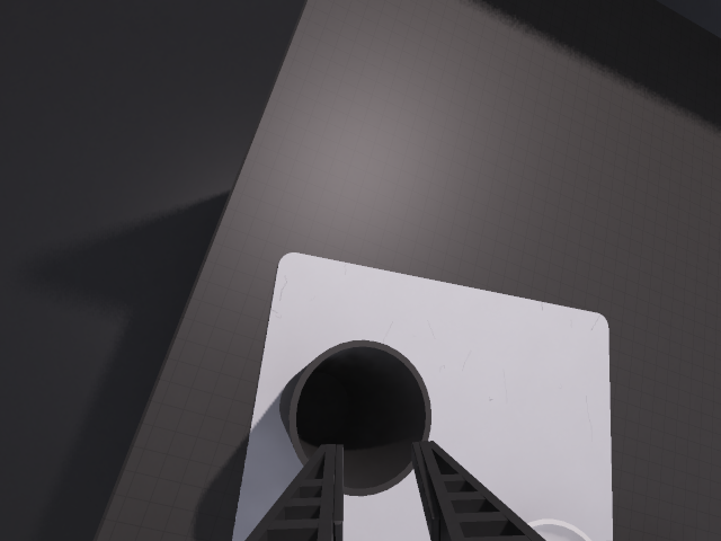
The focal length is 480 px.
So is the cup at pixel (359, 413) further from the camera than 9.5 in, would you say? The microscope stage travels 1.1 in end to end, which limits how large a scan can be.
yep
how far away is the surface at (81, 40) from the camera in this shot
about 45.2 in
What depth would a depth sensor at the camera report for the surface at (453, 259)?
about 14.1 in
